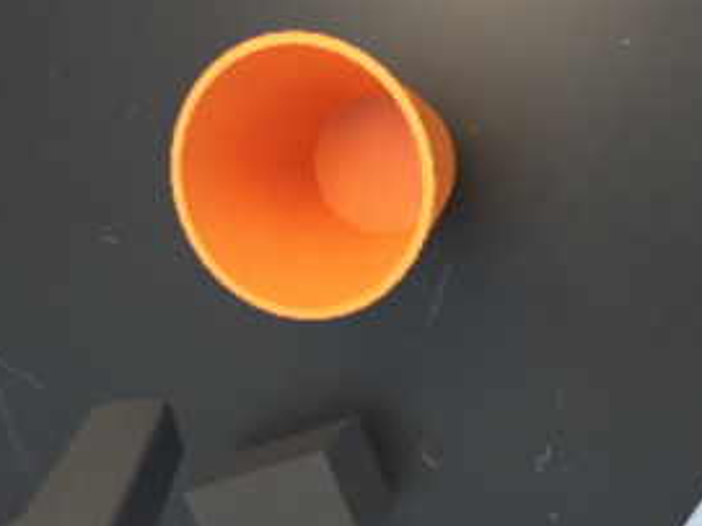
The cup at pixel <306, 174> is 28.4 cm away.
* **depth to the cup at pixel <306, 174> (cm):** 28.4
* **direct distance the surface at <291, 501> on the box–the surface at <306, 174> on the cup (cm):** 12.1
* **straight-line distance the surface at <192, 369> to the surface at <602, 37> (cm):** 21.1
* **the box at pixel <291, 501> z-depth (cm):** 28.4
